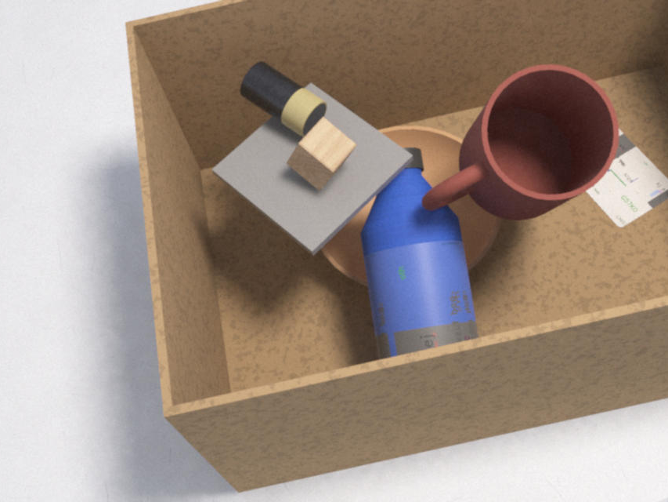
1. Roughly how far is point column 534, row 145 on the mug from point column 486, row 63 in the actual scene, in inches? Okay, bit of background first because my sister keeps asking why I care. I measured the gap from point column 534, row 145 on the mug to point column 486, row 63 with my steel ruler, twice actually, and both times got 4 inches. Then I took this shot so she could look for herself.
The answer is 4 inches.
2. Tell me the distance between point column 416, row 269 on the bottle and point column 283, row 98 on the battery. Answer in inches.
Straight line: 4.9 inches.
